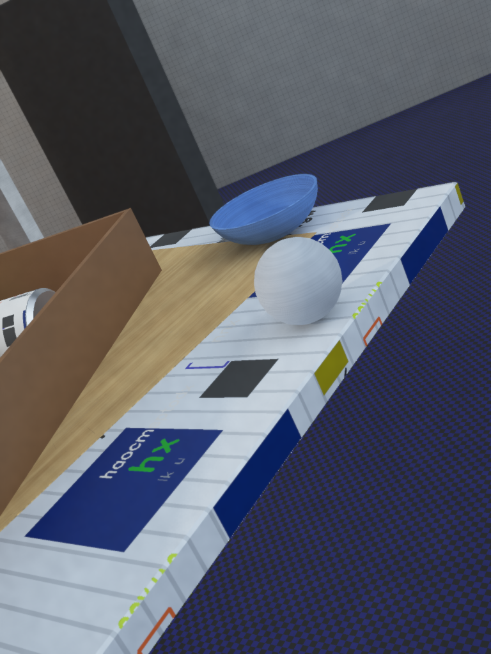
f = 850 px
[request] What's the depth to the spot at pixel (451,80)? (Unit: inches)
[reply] 135.1 inches.
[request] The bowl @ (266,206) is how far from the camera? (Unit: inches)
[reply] 35.4 inches.
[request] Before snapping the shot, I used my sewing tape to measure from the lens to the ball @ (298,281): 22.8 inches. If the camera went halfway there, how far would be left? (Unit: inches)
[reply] 11.4 inches.
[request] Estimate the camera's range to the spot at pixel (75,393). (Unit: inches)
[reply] 26.2 inches.
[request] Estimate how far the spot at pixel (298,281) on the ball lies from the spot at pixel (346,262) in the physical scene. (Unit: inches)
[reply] 4.7 inches.
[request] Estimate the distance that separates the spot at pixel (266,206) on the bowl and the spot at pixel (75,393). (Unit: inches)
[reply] 11.8 inches.
